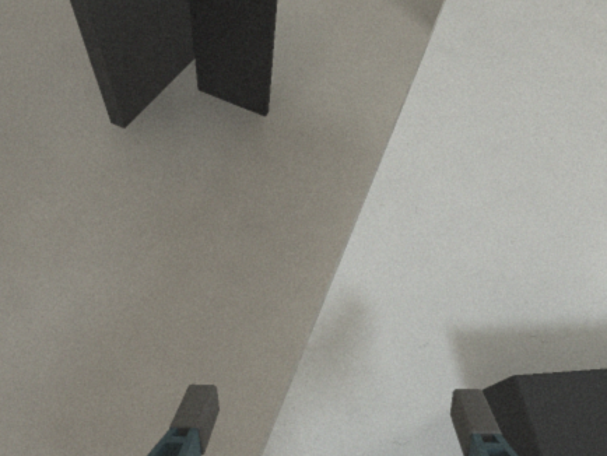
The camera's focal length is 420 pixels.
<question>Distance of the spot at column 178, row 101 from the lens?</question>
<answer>155.8 centimetres</answer>
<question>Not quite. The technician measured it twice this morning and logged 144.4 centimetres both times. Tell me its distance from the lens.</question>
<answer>144.4 centimetres</answer>
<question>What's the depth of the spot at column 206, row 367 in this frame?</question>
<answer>98.8 centimetres</answer>
